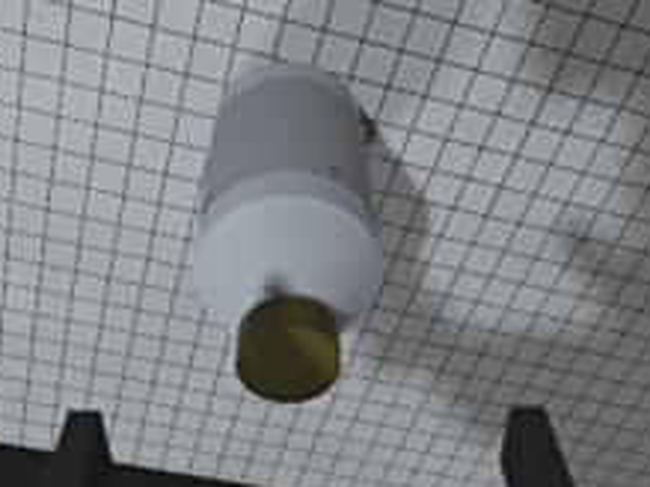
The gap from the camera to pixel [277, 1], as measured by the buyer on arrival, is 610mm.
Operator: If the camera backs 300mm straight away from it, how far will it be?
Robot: 910mm
